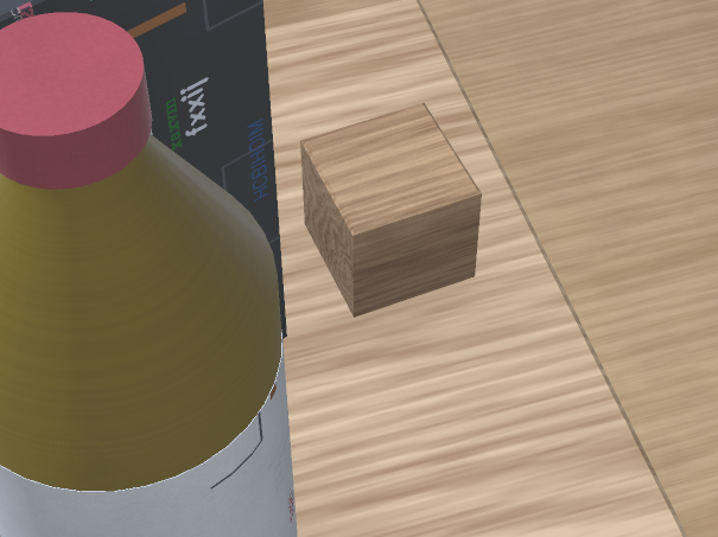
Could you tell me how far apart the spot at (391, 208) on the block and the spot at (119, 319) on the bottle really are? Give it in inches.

7 in

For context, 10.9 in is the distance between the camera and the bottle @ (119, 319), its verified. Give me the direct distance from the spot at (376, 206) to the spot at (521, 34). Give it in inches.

43.6 in

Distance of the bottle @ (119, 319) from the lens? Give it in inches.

10.9 in

